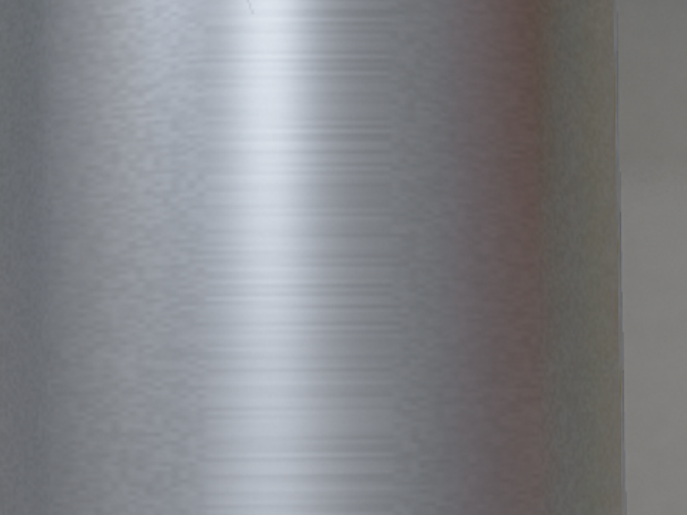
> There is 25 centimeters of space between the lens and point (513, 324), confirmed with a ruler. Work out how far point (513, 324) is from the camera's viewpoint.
25 centimeters.
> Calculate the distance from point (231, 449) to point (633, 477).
53.6 centimeters.
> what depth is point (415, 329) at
24.3 centimeters.
